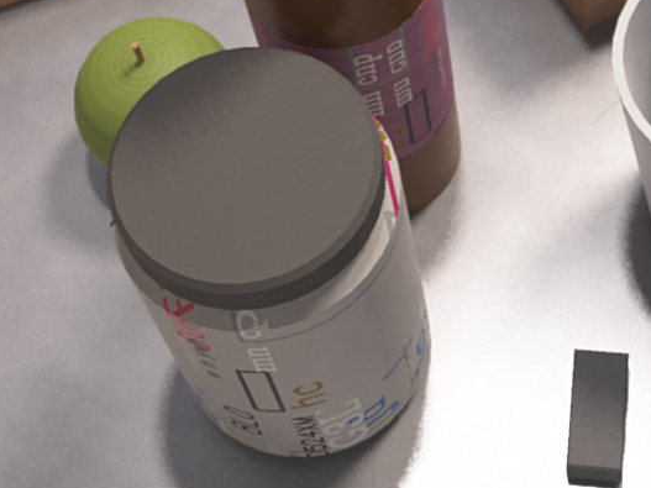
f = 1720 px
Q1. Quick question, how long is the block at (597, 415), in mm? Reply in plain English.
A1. The true length of the block at (597, 415), not its pixel size, is 41 mm.

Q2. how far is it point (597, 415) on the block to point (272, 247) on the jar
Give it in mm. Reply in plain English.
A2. The segment joining point (597, 415) on the block and point (272, 247) on the jar has a length of 146 mm.

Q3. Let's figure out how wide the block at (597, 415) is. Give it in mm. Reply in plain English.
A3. In reality, the block at (597, 415) is 17 mm wide.

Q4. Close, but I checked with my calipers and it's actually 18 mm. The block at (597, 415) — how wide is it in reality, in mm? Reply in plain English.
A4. In reality, the block at (597, 415) is 18 mm wide.

